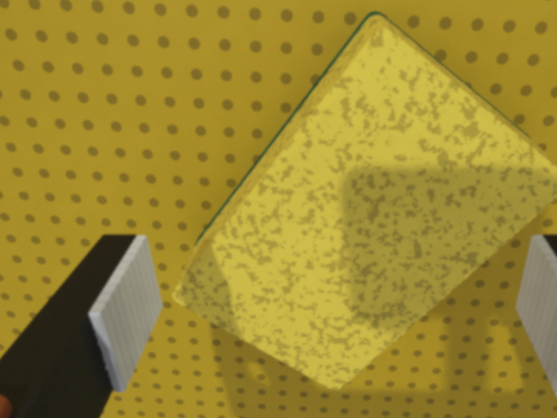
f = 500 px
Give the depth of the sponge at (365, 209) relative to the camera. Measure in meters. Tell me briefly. The depth is 0.13m.
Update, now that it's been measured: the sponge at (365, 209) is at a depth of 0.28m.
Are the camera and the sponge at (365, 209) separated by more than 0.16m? yes
